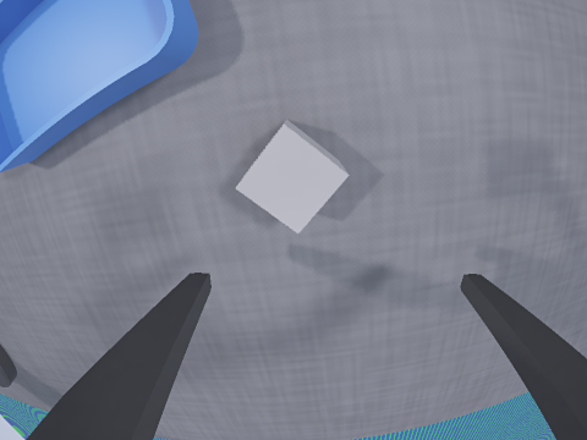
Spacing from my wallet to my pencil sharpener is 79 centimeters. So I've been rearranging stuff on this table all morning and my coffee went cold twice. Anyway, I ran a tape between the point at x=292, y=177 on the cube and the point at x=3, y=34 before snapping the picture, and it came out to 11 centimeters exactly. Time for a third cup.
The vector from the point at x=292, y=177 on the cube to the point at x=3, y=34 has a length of 11 centimeters.
